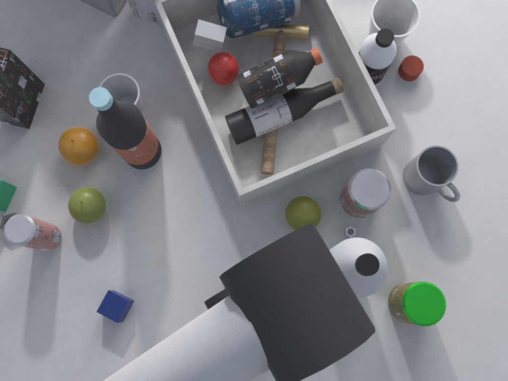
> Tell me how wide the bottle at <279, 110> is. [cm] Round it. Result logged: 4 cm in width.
4
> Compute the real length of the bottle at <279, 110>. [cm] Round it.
17
